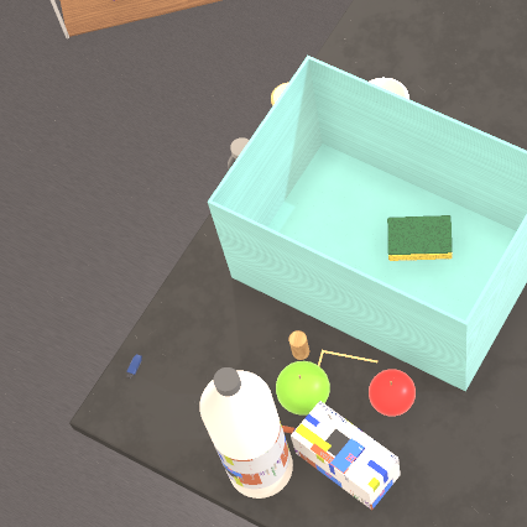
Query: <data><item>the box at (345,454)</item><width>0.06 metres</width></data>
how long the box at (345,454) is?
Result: roughly 0.11 metres
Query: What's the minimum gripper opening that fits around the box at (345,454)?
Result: 0.06 metres
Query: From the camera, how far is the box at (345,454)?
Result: roughly 1.42 metres
